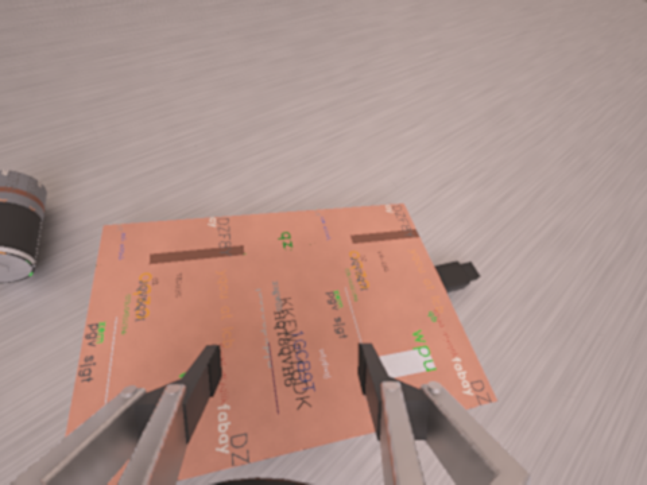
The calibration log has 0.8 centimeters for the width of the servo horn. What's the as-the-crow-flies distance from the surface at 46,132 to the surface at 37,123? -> 1.6 centimeters.
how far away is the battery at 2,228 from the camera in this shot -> 17.1 centimeters.
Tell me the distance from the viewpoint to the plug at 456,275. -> 22.7 centimeters.
